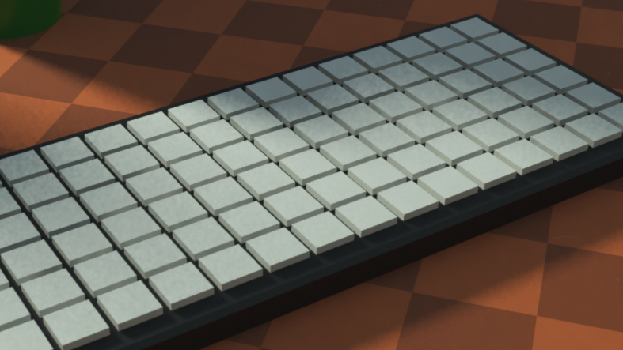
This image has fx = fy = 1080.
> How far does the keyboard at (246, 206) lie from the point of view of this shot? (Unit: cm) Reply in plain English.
About 39.3 centimetres from the camera.
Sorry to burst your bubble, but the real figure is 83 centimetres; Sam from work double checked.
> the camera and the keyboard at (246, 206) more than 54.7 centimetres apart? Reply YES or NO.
YES.
